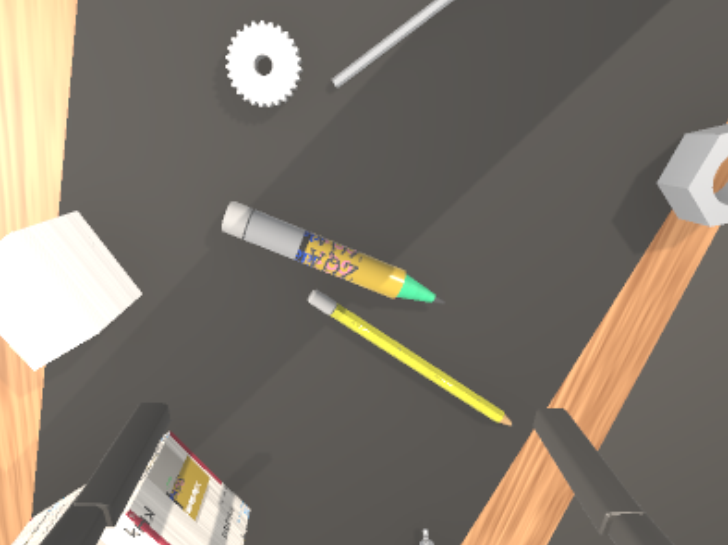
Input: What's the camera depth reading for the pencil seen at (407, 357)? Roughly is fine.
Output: 9 inches
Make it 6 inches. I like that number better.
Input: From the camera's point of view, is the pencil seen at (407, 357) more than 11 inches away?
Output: No
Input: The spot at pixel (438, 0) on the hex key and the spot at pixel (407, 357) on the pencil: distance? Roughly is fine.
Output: 6 inches
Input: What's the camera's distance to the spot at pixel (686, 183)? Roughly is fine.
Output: 8 inches
